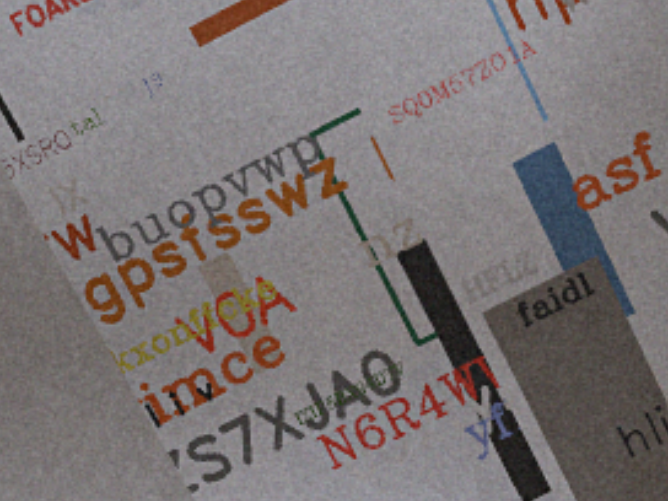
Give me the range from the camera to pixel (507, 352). 18.2 cm.
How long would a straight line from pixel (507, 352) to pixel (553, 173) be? 3.7 cm.
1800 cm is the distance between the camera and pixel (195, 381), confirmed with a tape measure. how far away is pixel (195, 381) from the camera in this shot 1800 cm can't be right. It looks like about 19.4 cm.
